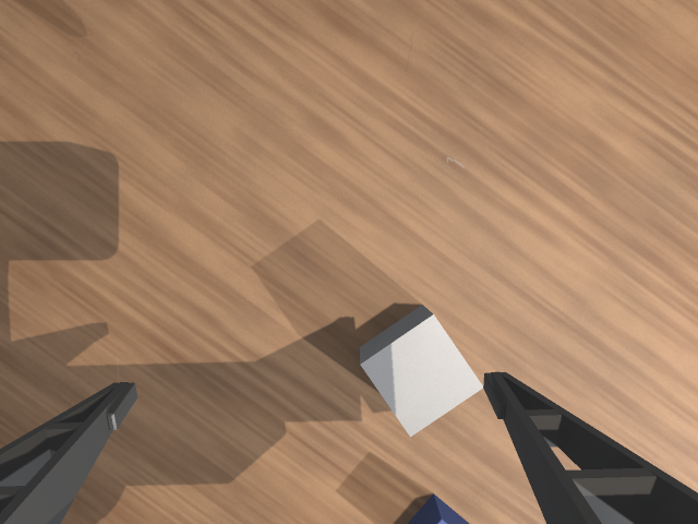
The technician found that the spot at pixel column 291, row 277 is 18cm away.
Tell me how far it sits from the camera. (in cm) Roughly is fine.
18cm
